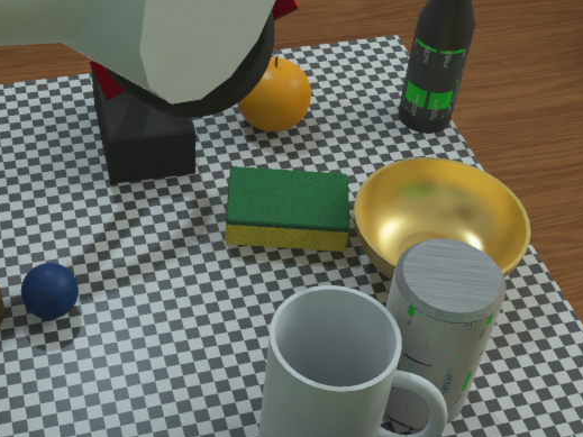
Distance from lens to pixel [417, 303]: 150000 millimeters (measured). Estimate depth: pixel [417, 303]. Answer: 150000 millimeters can't be right. It looks like about 557 millimeters.
